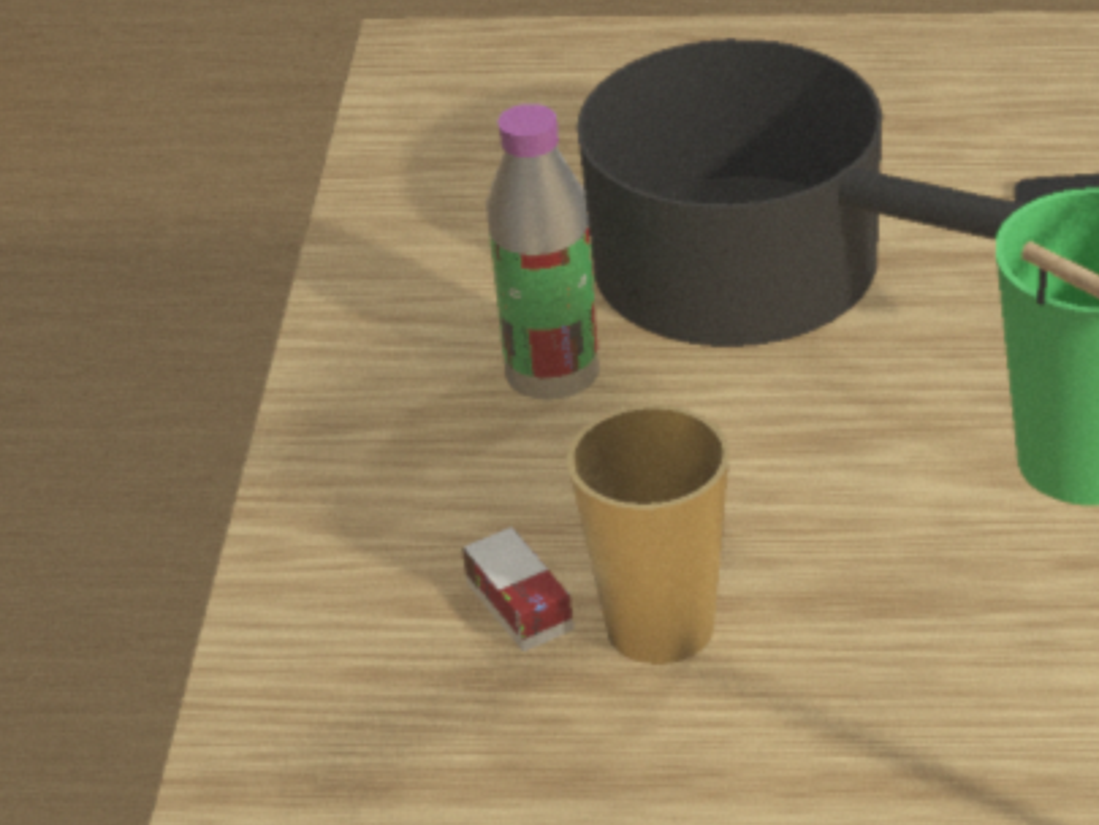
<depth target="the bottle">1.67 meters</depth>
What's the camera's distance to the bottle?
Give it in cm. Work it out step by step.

Distance from the camera = 167.0 cm (your figure)
Answer: 167.0 cm
